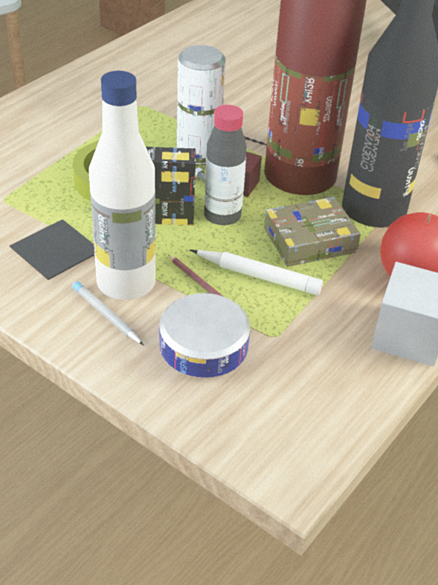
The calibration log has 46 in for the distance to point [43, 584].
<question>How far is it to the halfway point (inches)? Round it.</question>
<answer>23</answer>
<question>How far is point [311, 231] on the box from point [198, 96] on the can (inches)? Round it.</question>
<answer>6</answer>
